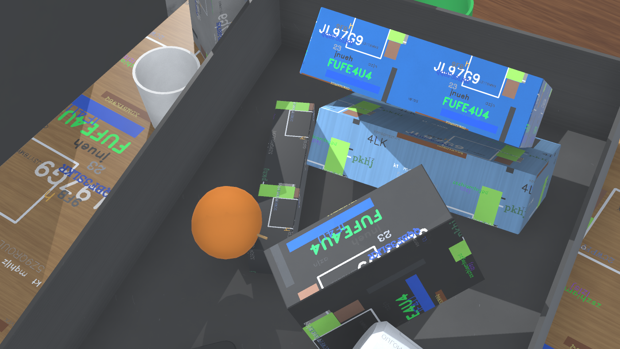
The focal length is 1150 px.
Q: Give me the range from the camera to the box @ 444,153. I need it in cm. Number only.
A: 104.5
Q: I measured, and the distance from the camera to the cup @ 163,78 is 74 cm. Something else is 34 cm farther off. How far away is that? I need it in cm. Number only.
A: 108
